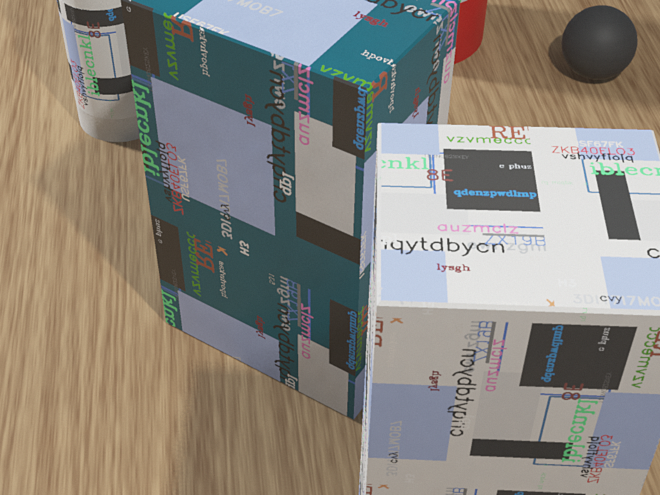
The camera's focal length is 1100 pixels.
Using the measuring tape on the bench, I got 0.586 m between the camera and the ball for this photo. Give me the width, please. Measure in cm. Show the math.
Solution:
Distance = 58.6 cm (given)
Endpoints: (572, 69), (626, 15)
Size in the image = √((626 - 572)² + (69 - 15)²) = 76 px
Actual size = distance × size in the image / focal length = 58.6 × 76 / 1100 = 4.0 cm
